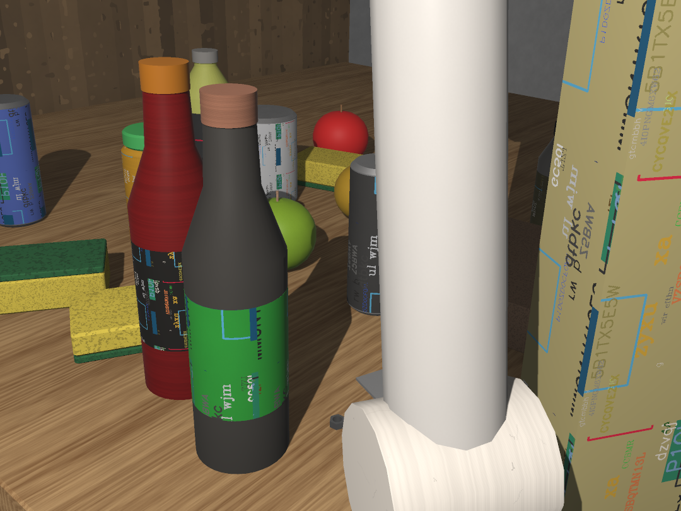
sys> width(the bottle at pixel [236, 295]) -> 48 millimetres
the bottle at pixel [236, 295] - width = 48 millimetres
